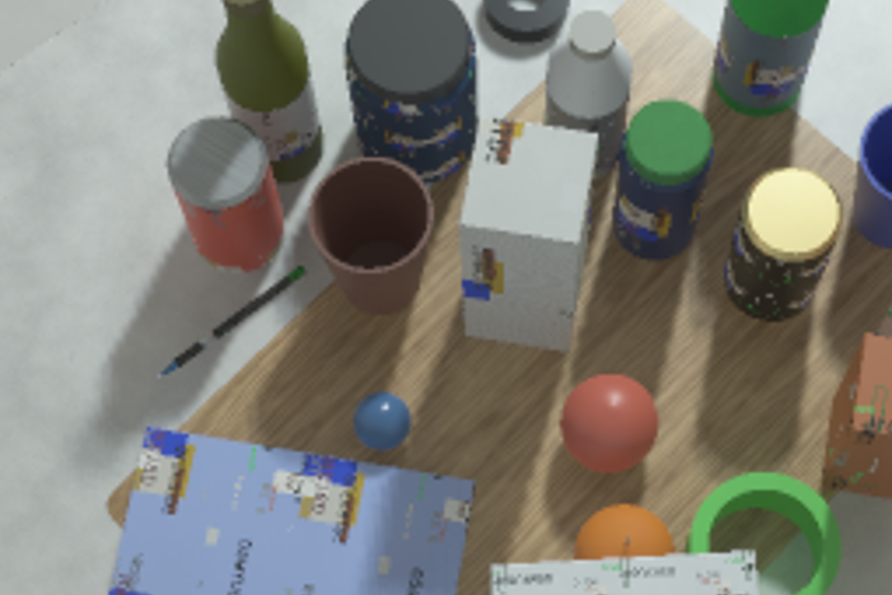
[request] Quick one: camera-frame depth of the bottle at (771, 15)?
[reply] 4.3 ft
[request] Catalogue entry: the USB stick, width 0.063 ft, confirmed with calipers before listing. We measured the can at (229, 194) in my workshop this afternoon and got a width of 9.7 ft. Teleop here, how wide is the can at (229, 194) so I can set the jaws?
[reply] Roughly 0.2 ft. The 9.7 ft figure must have the wrong number or unit.
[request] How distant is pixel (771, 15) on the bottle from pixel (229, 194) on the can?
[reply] 1.2 ft
